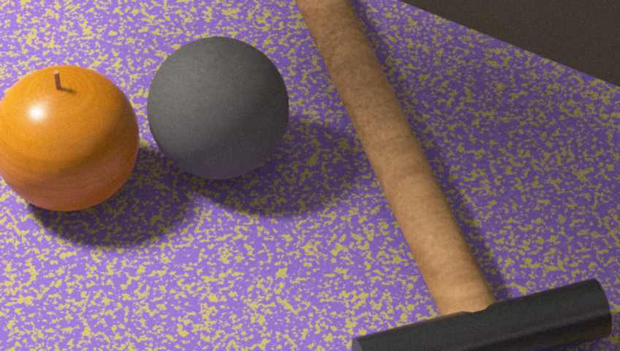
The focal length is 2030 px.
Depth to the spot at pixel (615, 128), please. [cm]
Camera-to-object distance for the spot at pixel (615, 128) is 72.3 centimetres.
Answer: 72.3 centimetres.
